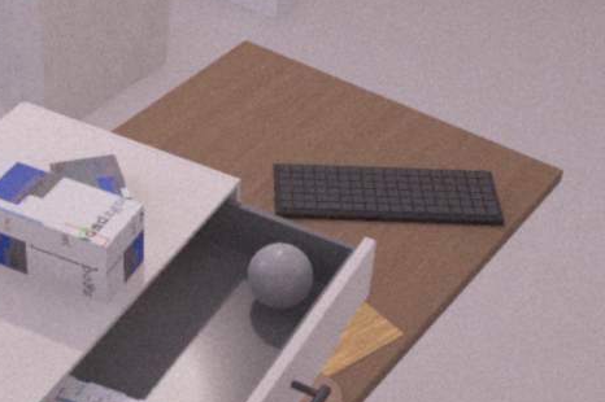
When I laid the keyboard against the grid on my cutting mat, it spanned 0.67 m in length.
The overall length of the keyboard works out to 0.67 m.
